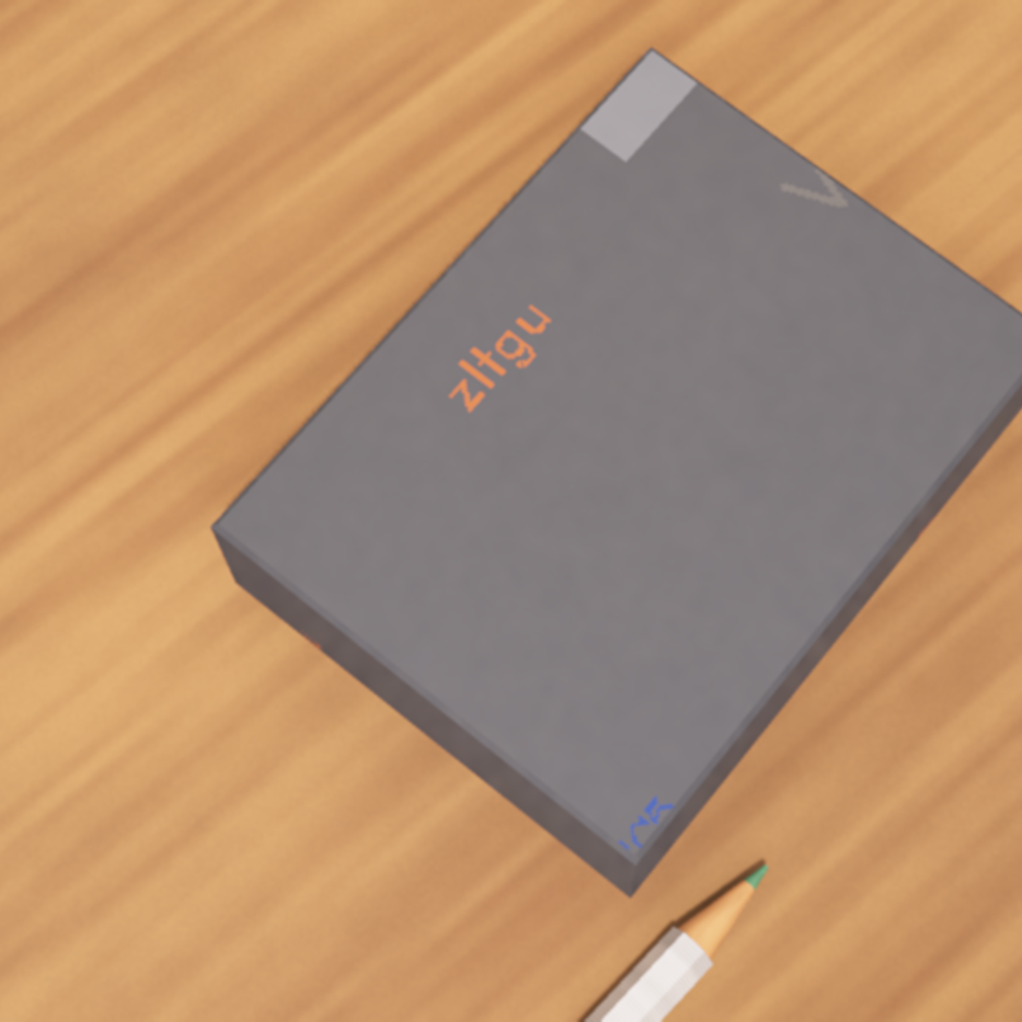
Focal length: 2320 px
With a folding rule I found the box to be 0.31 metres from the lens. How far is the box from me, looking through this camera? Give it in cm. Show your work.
Distance = 31.0 cm (your figure)
So the depth is 31.0 cm.
